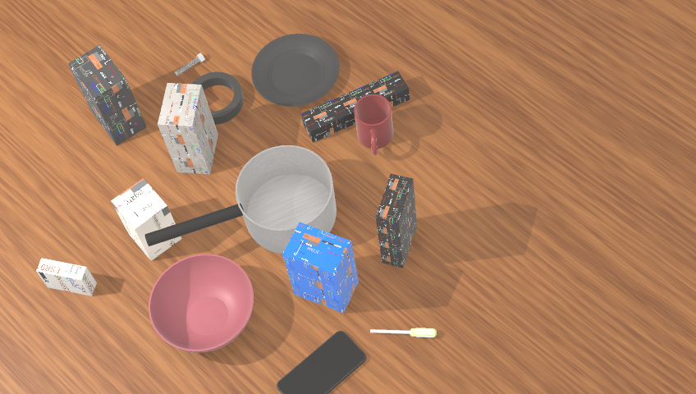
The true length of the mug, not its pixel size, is 0.12 m.
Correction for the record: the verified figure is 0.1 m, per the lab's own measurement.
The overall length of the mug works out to 0.1 m.
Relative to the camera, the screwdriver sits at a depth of 1.74 m.
